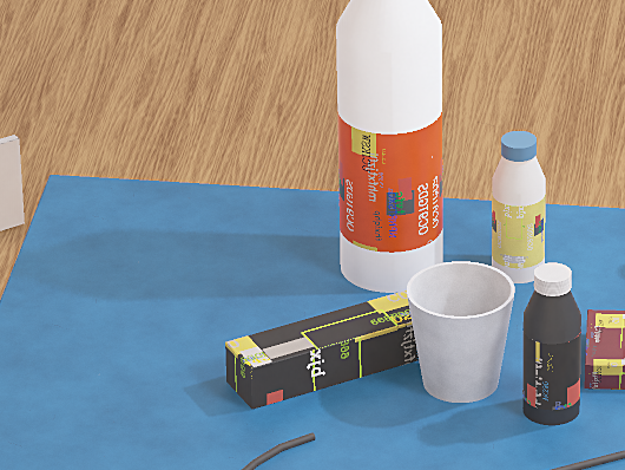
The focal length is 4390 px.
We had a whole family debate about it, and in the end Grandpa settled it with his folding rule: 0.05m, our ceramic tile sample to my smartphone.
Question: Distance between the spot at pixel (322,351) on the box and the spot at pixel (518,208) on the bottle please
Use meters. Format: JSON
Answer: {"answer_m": 0.23}

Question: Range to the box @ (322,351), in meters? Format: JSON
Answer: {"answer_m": 3.59}

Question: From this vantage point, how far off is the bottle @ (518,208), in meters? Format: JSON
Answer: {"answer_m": 3.7}

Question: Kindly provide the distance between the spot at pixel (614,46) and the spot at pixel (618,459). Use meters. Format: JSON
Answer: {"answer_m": 2.31}

